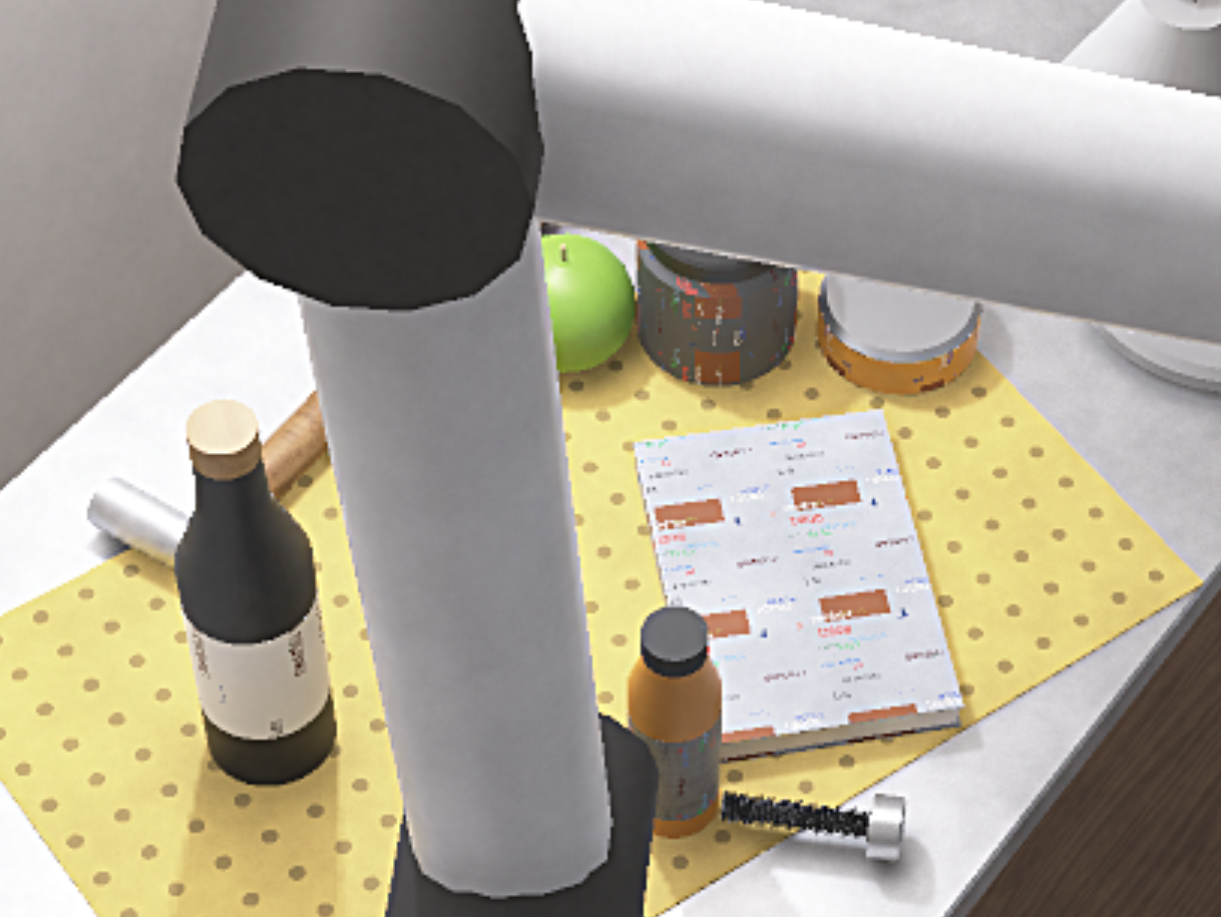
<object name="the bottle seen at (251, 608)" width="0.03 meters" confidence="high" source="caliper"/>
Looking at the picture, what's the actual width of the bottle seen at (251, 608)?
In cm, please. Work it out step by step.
Real span: about 3.0 cm (given)
There's nothing to calculate: the width is 3.0 cm.
